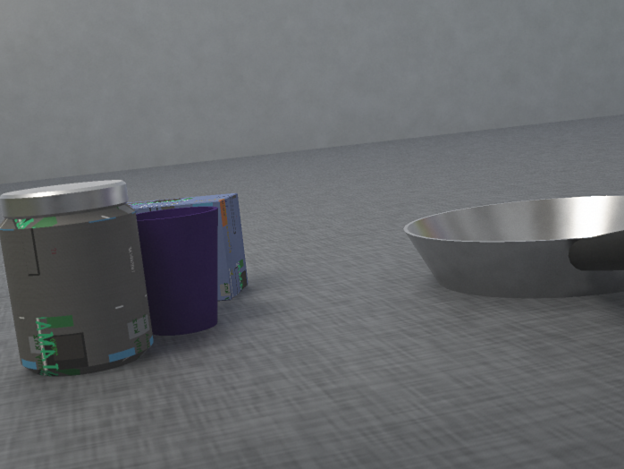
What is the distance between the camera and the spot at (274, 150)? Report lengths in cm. That's 369.5 centimetres.
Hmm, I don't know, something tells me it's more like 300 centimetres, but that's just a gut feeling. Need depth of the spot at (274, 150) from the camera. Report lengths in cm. 369.5 centimetres from the camera.
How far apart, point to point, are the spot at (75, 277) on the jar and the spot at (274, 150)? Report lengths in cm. I get 318.5 centimetres.
